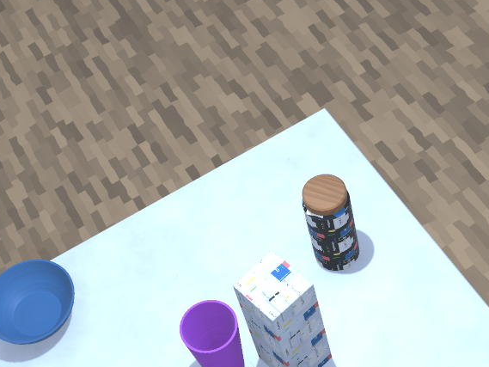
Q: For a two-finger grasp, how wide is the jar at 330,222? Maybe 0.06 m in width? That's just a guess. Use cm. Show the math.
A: Depth ≈ 146.1 cm
Edges: (308, 227), (353, 216)
Size in the image = √((353 - 308)² + (227 - 216)²) = 46 px
Focal length ≈ 1160 px
Real size = depth × size in the image / focal length = 146.1 × 46 / 1160 = 5.8 cm
